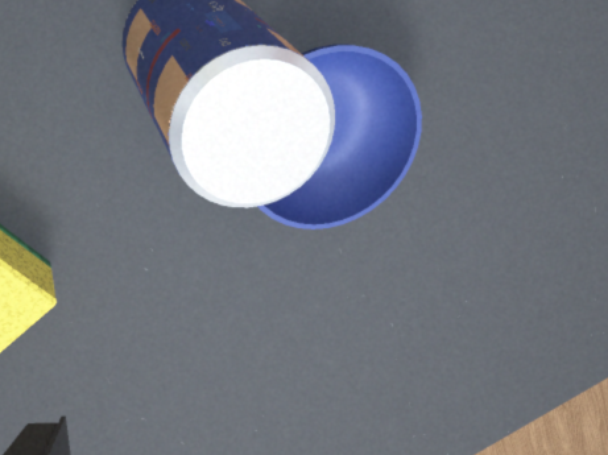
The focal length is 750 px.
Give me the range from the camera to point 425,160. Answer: approx. 0.471m
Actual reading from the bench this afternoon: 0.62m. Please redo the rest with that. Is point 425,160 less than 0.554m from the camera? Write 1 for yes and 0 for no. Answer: 0
